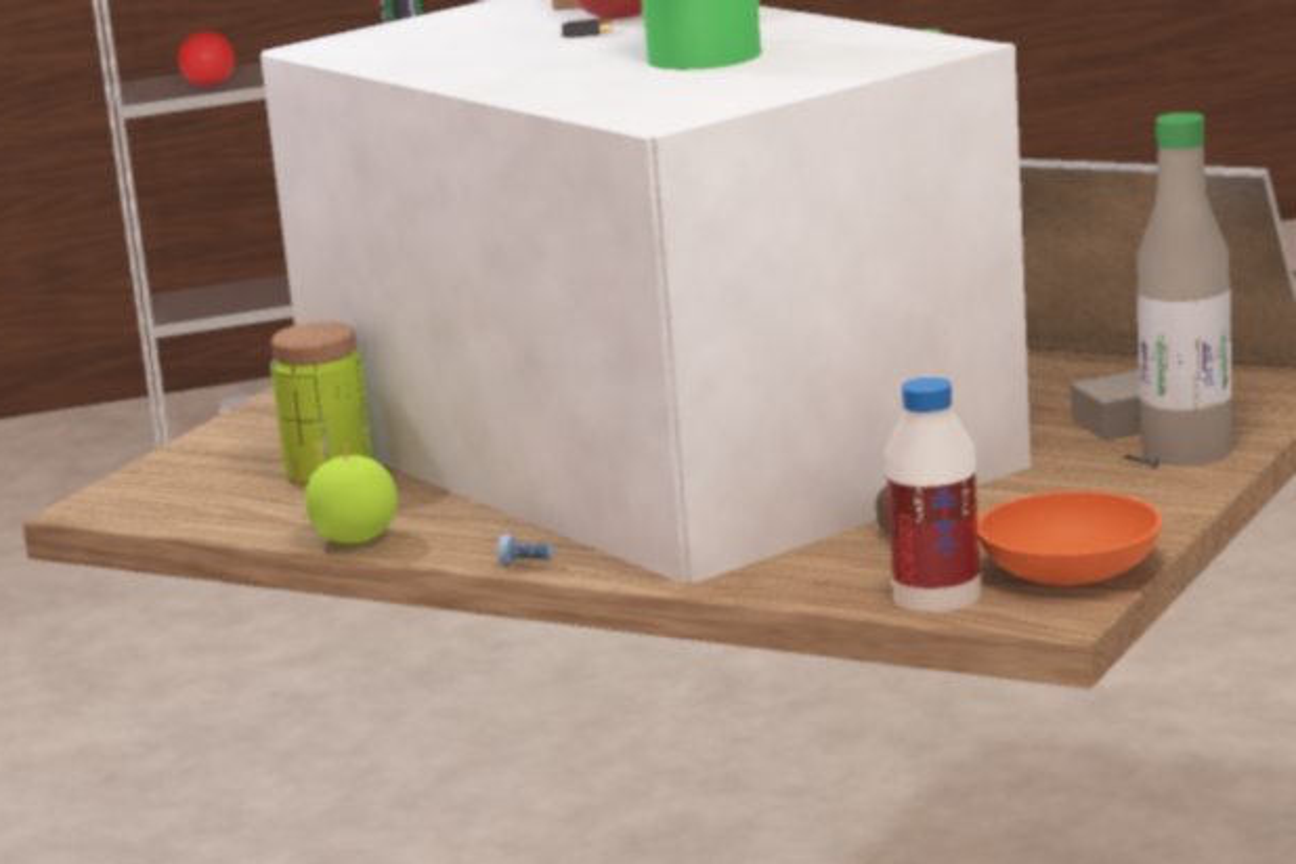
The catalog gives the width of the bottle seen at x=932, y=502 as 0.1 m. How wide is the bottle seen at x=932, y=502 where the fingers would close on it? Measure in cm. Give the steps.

True span ≈ 10.0 cm (as stated)
Answer: 10.0 cm
